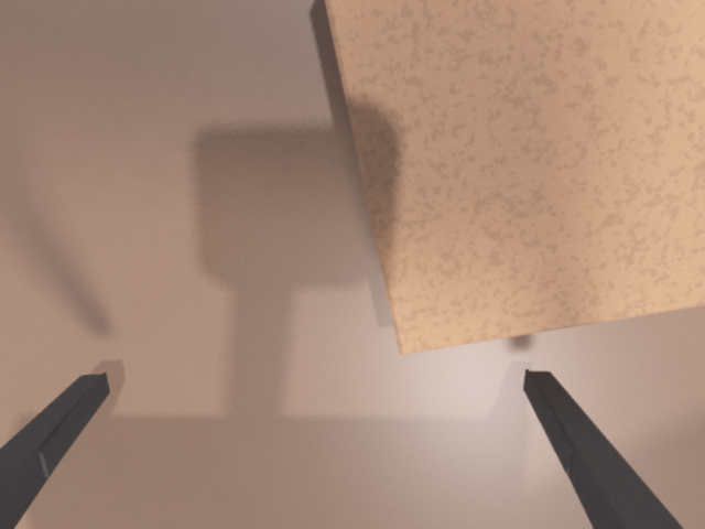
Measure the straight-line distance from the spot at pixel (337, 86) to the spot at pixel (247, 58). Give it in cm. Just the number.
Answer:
2
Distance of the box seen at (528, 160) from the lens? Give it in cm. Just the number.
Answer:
9.1
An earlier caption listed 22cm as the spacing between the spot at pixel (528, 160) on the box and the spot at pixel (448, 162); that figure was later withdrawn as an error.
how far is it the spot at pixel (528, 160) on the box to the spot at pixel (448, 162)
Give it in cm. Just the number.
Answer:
1.3
